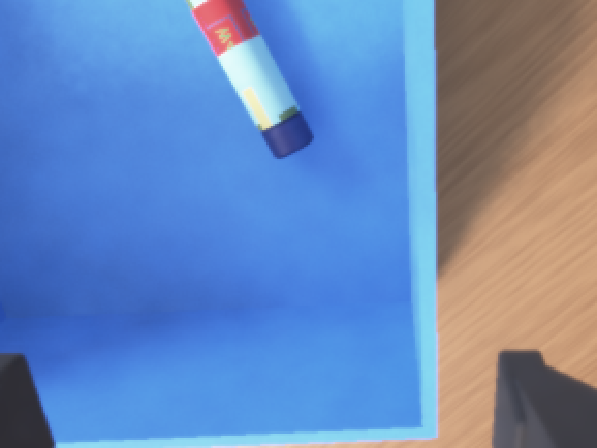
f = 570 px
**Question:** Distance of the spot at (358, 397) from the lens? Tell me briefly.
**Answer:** I'd estimate 156mm.

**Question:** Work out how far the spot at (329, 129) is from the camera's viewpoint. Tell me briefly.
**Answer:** Looks like 192mm.

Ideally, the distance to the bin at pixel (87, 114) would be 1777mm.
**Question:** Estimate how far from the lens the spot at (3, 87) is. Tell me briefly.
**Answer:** The camera is 205mm from the spot at (3, 87).

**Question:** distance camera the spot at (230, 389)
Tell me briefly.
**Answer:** Roughly 169mm.

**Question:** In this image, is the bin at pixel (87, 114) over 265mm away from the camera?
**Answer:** nope

